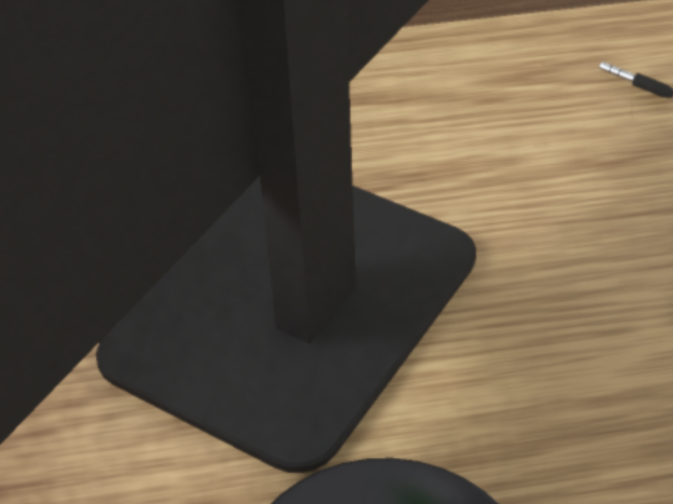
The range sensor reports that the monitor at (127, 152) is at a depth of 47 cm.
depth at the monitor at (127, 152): 47 cm.
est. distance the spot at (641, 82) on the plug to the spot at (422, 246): 20 cm.
